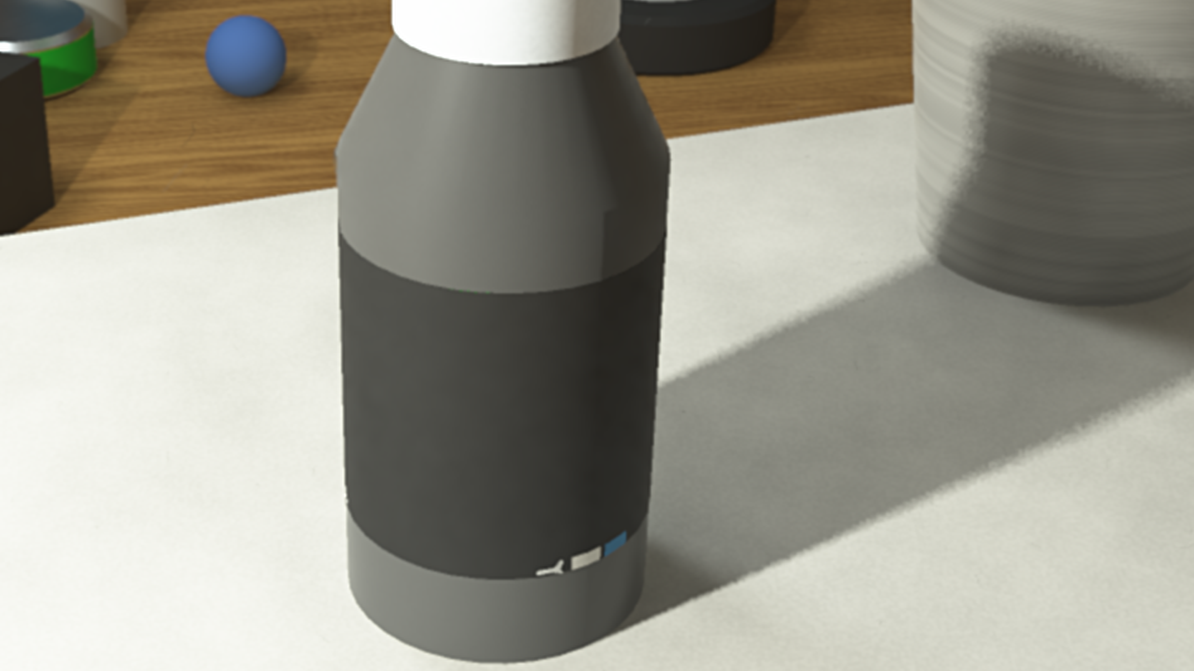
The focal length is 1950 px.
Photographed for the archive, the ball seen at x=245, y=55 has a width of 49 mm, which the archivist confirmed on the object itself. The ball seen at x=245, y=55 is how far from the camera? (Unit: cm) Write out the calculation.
Real size = 4.9 cm (as stated)
Opposite edges: (206, 55), (285, 55)
Size in the image = 285 - 206 = 79 px
Depth = focal length * real size / size in the image = 1950 * 4.9 / 79 = 120.9 cm
